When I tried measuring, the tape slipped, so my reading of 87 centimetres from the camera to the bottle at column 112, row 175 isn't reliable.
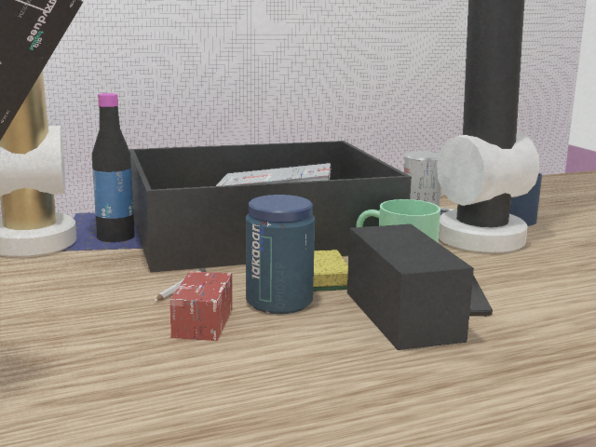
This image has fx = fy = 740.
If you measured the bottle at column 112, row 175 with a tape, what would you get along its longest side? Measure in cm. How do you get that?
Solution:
Distance ≈ 115.9 cm
Endpoints: (107, 93), (116, 241)
Apparent size = √((116 - 107)² + (241 - 93)²) = 148 px
Real size = distance · apparent size / focal length = 115.9 · 148 / 740 = 23.2 cm
